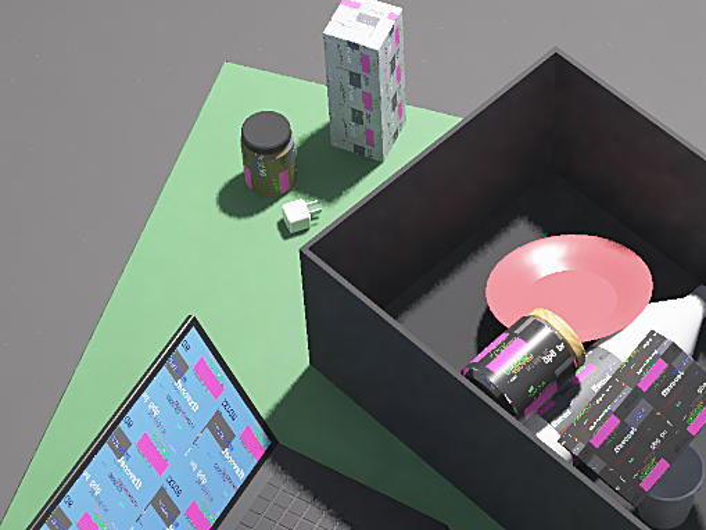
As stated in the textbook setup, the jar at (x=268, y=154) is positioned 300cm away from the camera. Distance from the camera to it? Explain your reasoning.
Depth ≈ 300.0 cm (as stated)
No estimate is needed, so the answer is 300.0 cm.
